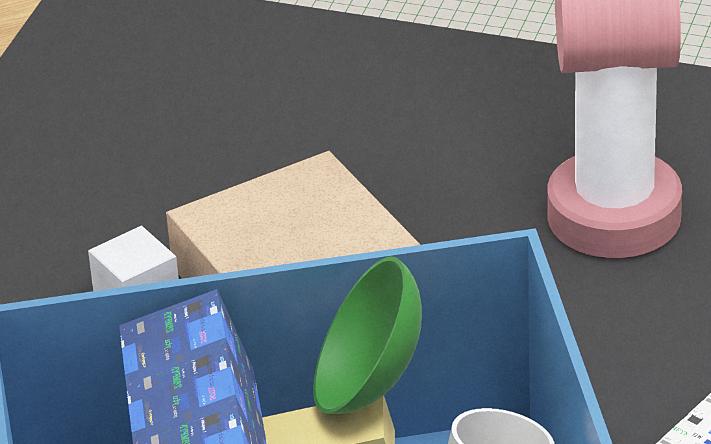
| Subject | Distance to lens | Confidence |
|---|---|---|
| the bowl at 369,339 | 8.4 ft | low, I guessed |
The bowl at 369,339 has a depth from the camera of 6.6 ft.
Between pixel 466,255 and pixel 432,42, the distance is 1.7 ft.
